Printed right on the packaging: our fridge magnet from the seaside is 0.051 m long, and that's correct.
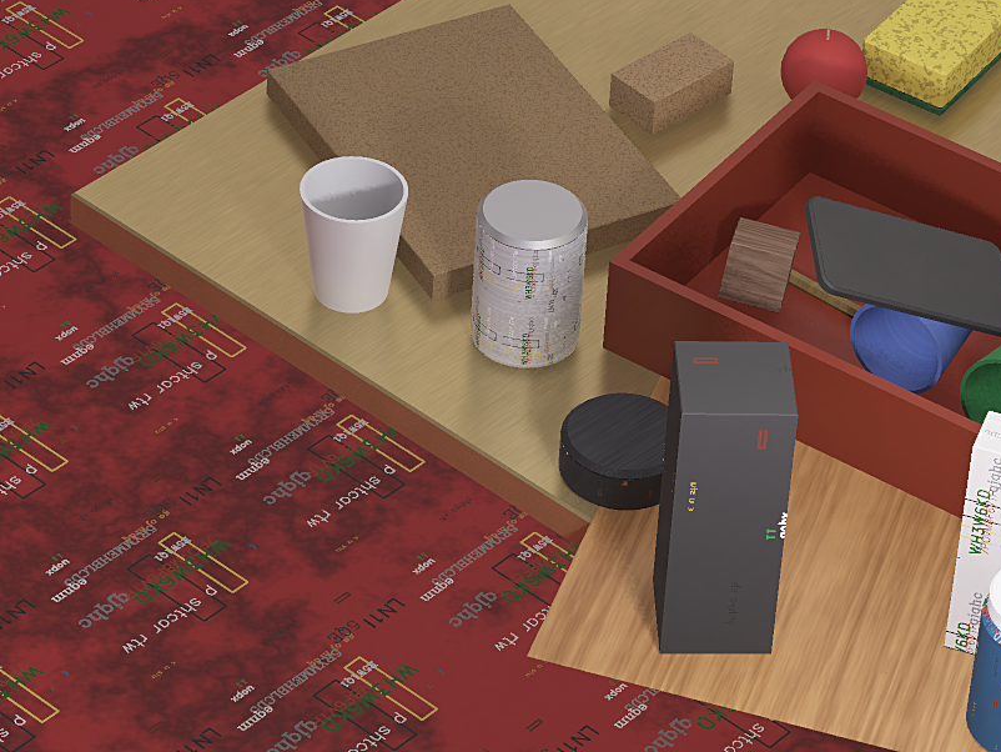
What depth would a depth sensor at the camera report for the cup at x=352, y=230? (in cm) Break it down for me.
Real span ≈ 10.5 cm
Endpoints: (349, 156), (370, 309)
Apparent span = sqrt((370 - 349)^2 + (309 - 156)^2) = 154 px
Focal length ≈ 4660 px
Depth = focal length * real span / apparent span = 4660 * 10.5 / 154 = 317.7 cm
